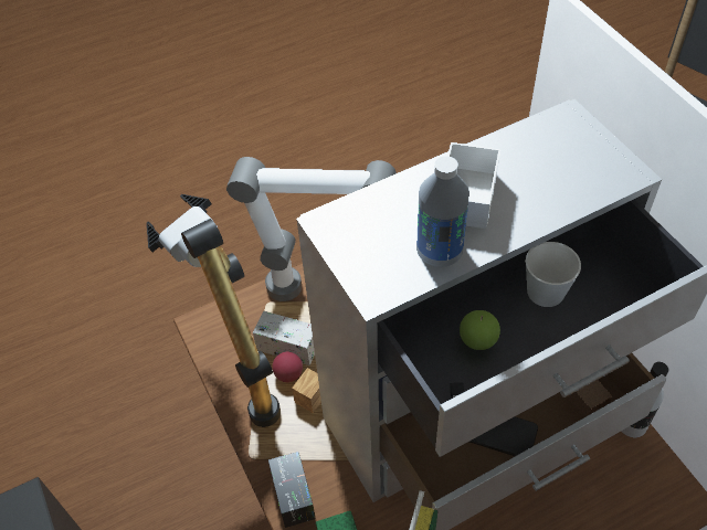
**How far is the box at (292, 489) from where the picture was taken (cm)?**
The depth of the box at (292, 489) is 161.8 centimeters.

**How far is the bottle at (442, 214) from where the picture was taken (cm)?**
The distance from the camera to the bottle at (442, 214) is 111.6 centimeters.

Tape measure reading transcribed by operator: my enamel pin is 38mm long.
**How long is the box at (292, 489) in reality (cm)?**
The span of the box at (292, 489) along its longest direction is 13.1 centimeters.

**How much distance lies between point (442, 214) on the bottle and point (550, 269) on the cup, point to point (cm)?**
Measured point to point, point (442, 214) on the bottle and point (550, 269) on the cup are 32.9 centimeters apart.

